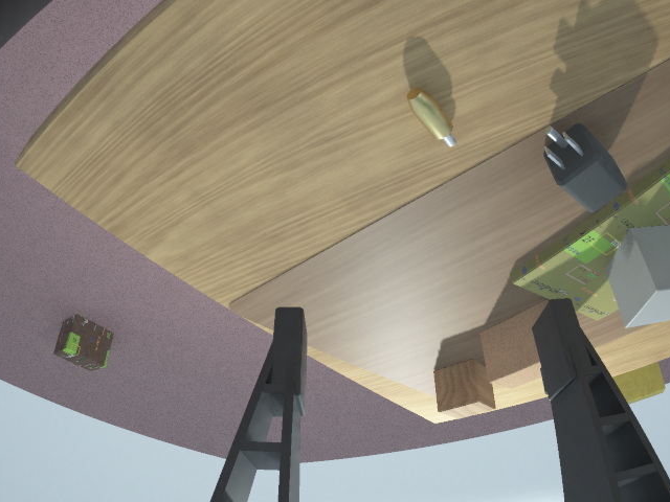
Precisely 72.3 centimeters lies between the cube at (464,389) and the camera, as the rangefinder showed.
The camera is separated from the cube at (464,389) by 72.3 centimeters.
